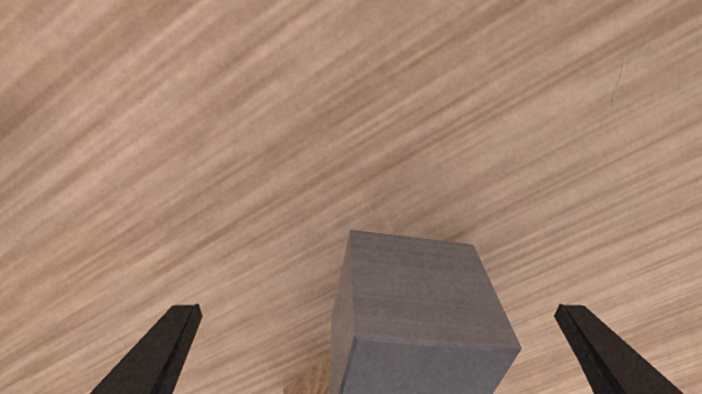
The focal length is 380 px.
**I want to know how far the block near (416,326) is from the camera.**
84 millimetres

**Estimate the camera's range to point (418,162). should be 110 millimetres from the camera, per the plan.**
101 millimetres

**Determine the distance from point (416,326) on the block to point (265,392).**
99 millimetres

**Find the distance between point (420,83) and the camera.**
90 millimetres

